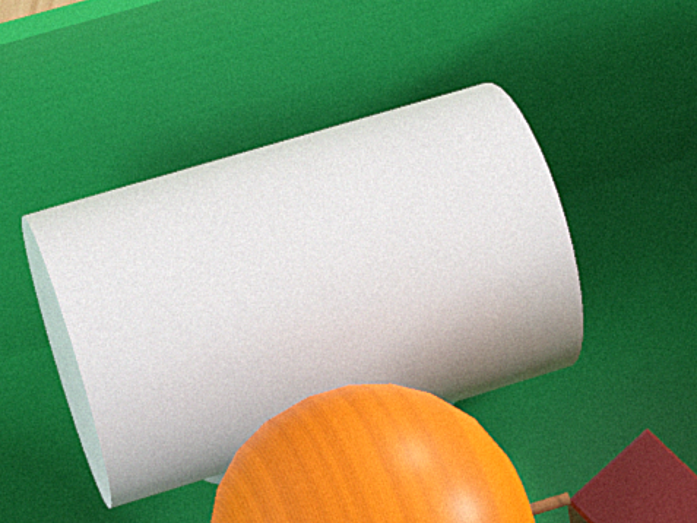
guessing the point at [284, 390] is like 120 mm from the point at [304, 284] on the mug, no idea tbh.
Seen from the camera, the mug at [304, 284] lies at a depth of 551 mm.
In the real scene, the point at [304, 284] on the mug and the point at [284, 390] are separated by 24 mm, point to point.
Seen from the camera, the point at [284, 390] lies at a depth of 555 mm.
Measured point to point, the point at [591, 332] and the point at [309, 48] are 114 mm apart.
